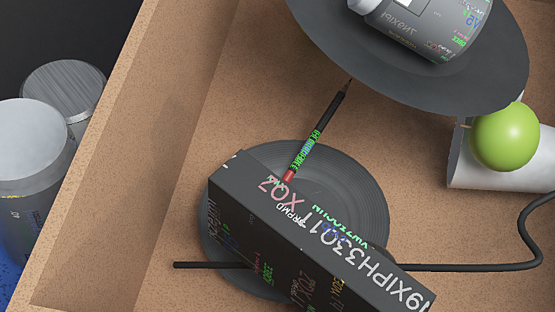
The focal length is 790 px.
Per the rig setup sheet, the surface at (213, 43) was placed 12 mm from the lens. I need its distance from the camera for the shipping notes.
That 12 mm doesn't fit this picture. I'd estimate 812 mm.

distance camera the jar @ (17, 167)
592 mm.

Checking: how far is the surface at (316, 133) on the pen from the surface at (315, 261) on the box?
244 mm.

